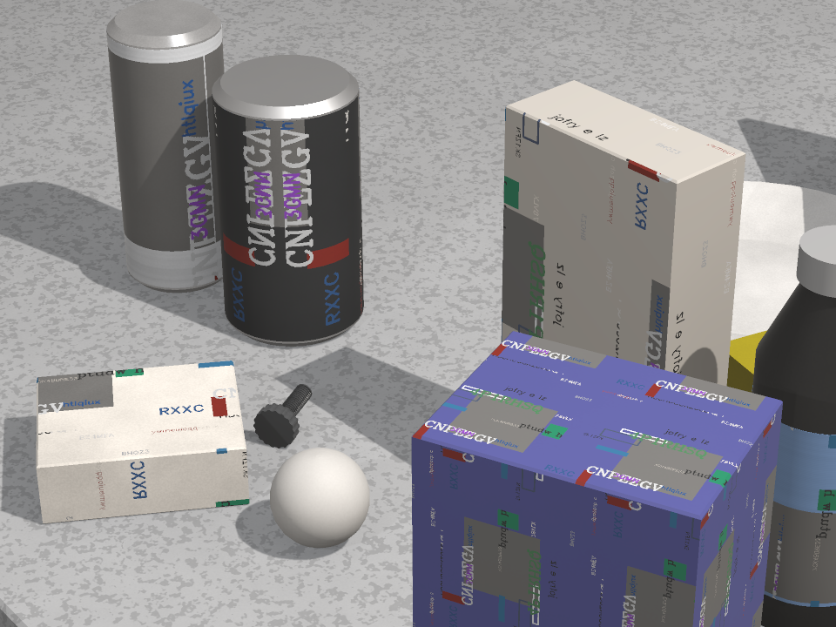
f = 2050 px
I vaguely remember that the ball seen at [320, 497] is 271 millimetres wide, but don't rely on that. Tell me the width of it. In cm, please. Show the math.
Distance from the camera ≈ 80.6 cm
Opposite edges: (270, 497), (368, 497)
Apparent size = 368 - 270 = 98 px
Actual size = distance from the camera * apparent size / focal length = 80.6 * 98 / 2050 = 3.9 cm
